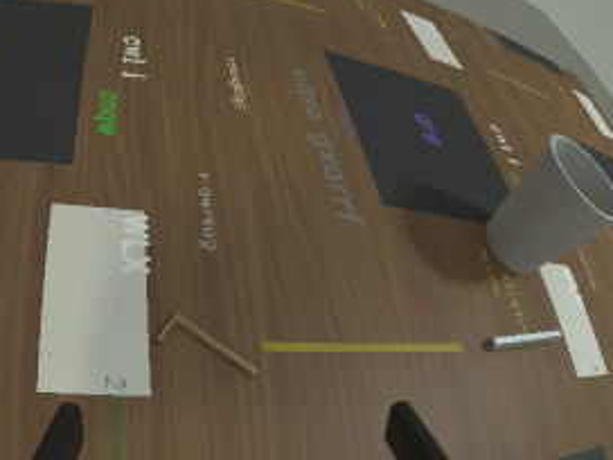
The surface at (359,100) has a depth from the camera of 15 in.
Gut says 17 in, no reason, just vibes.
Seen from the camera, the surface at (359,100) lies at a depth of 15 in.
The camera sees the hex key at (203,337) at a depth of 8 in.
